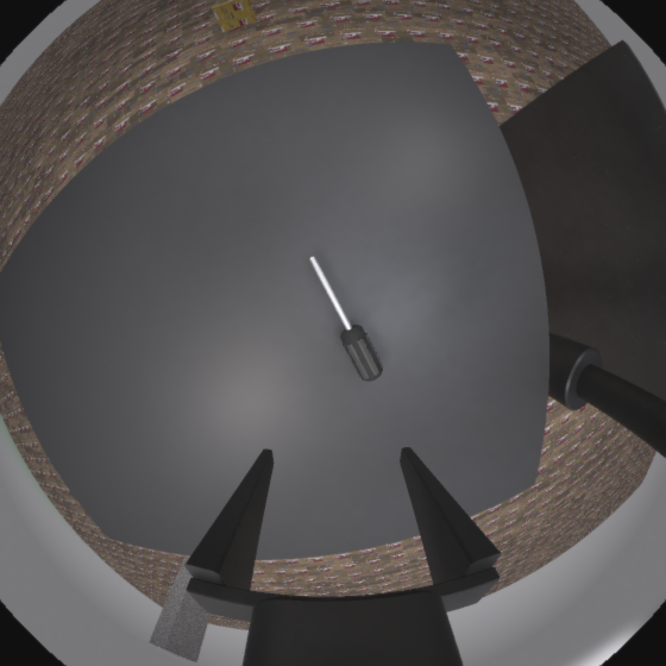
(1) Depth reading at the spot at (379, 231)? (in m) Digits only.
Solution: 0.218
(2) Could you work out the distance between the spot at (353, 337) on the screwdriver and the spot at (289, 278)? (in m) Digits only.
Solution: 0.075
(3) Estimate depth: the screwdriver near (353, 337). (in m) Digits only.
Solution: 0.215
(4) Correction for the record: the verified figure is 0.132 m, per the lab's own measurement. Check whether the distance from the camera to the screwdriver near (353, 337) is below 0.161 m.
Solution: yes
